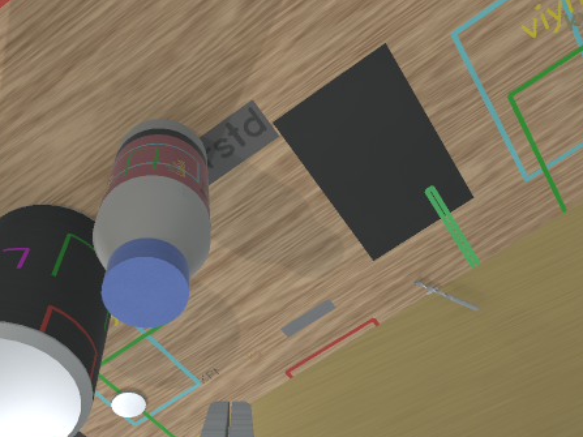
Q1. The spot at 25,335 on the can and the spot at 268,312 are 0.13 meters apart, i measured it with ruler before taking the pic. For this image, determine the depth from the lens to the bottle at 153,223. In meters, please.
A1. about 0.166 meters

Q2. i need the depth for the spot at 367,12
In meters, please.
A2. about 0.225 meters

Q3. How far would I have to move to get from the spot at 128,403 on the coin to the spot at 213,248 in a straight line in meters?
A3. about 0.098 meters

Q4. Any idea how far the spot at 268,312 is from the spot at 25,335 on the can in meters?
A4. 0.13 meters

